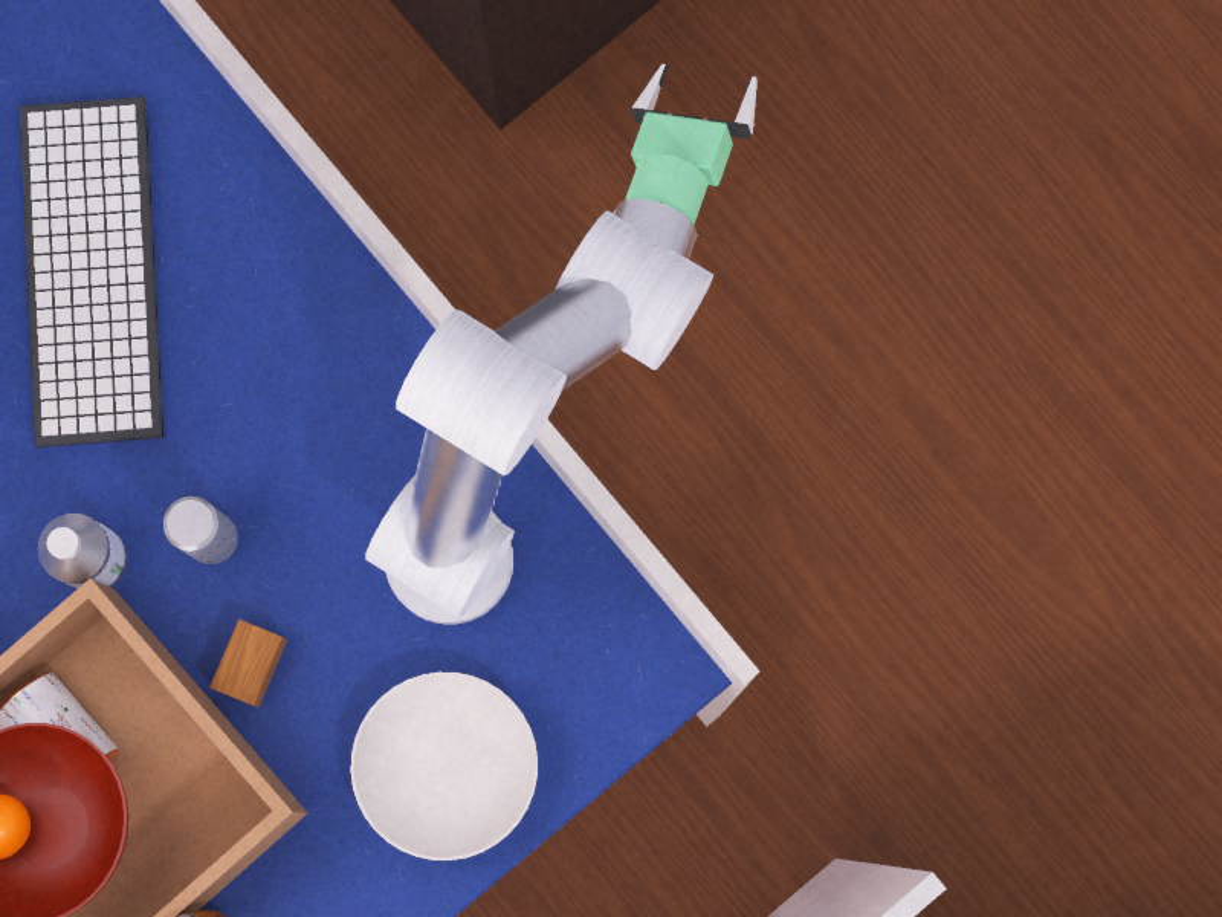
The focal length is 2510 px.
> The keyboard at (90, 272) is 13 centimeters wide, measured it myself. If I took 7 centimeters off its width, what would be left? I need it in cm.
6 centimeters
